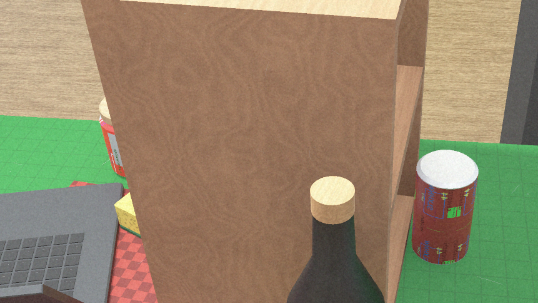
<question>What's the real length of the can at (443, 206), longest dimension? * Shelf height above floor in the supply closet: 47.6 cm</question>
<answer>13.2 cm or so.</answer>
